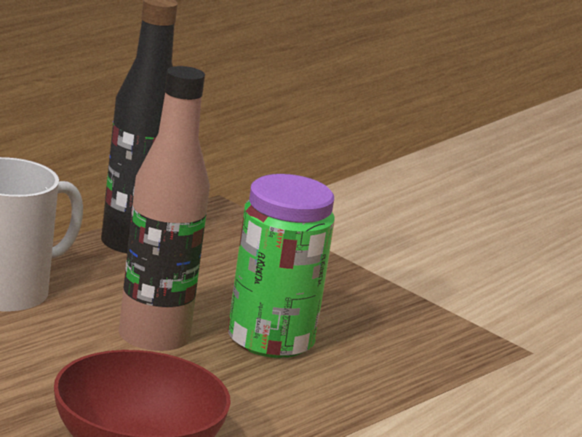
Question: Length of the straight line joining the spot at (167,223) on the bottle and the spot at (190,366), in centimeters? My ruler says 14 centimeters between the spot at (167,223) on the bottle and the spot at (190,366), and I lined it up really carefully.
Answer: 14 centimeters.

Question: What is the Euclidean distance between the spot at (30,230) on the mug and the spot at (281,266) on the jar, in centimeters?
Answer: 23 centimeters.

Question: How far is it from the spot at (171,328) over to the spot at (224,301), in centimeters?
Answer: 13 centimeters.

